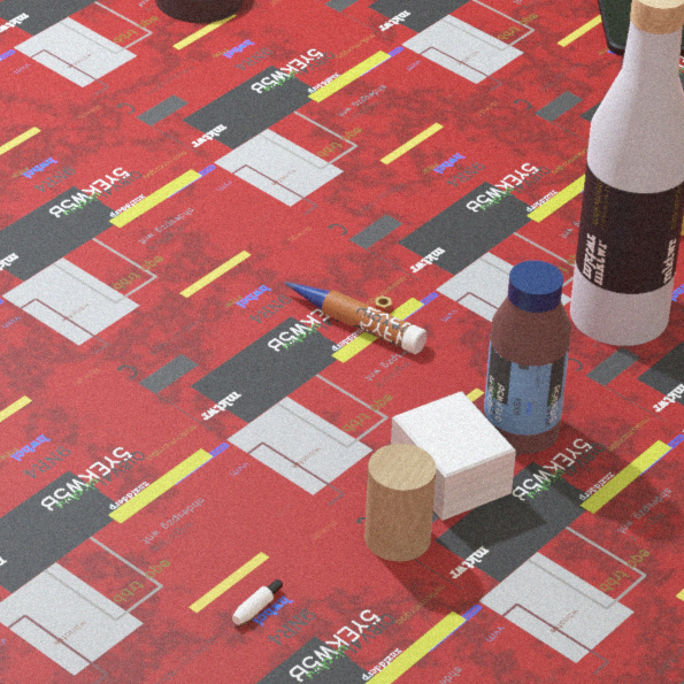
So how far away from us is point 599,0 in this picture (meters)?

approximately 1.92m

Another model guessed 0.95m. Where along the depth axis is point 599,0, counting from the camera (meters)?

approximately 1.92m

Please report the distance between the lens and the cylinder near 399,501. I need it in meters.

approximately 1.47m

